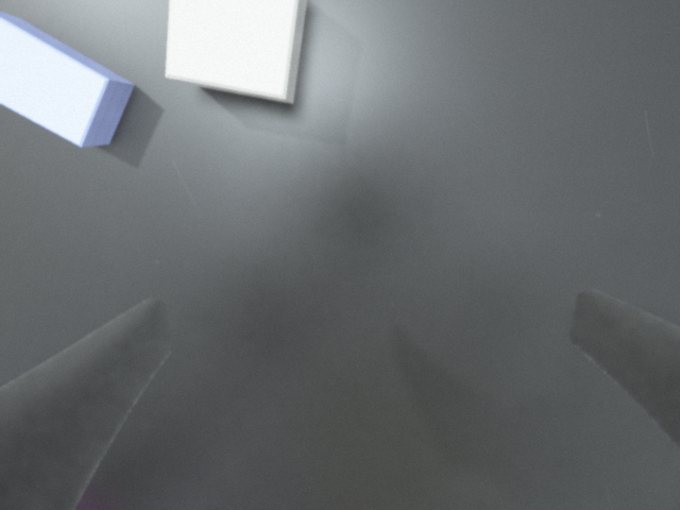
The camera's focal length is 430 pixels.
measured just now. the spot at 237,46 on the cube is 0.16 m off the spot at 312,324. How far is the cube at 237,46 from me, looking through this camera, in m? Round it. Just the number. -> 0.18
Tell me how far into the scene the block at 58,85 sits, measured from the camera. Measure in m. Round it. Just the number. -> 0.2
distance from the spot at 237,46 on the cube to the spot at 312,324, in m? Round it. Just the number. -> 0.16
